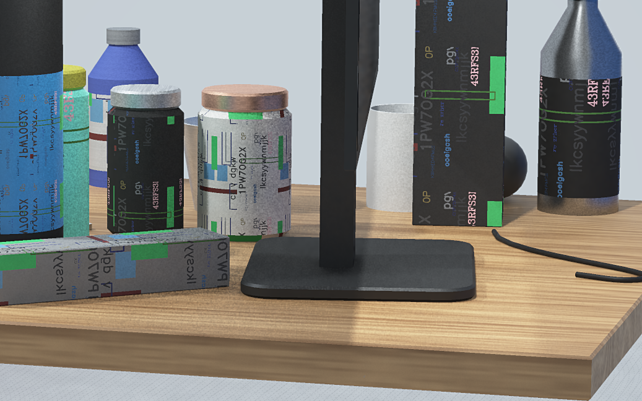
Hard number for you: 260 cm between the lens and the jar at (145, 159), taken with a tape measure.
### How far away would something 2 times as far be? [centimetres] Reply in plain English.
It works out to 520 cm.

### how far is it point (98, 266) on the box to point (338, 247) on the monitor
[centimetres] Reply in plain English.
A straight line from point (98, 266) on the box to point (338, 247) on the monitor would be 20 cm long.

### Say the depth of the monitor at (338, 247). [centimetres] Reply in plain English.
The depth of the monitor at (338, 247) is 243 cm.

